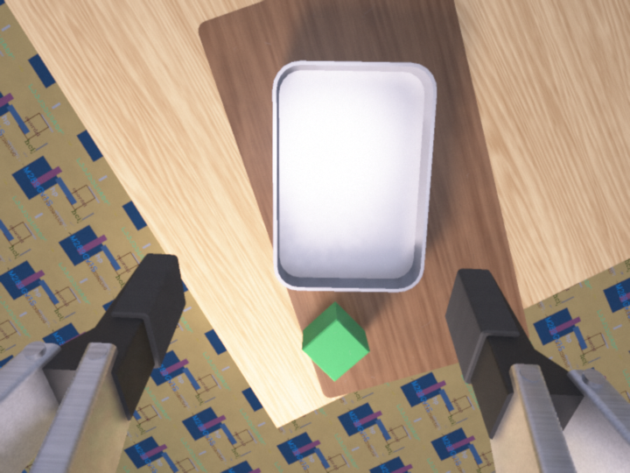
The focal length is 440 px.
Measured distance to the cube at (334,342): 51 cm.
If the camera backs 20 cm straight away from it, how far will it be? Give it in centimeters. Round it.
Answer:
71 cm
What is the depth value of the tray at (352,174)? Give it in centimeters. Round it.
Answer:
about 52 cm
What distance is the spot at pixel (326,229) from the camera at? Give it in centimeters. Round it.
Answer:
about 54 cm
